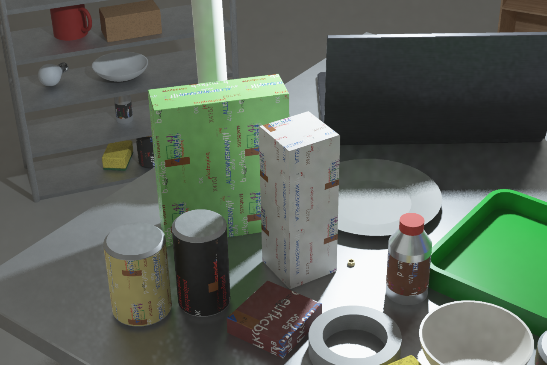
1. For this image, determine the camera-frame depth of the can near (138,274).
1155 mm
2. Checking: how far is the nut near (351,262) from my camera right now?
1297 mm
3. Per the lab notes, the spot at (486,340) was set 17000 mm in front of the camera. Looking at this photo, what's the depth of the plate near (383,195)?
1429 mm
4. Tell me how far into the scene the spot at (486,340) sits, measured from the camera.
I think there's been a mix-up: it looks like 1159 mm, not 17000 mm.
